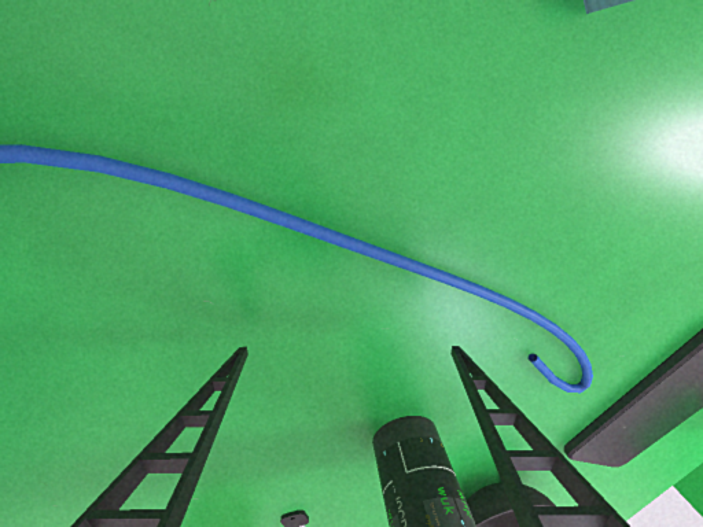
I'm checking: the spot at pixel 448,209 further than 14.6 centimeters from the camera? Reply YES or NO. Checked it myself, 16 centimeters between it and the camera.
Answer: YES
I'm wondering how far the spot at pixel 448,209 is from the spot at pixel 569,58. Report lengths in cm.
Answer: I get 8 centimeters.
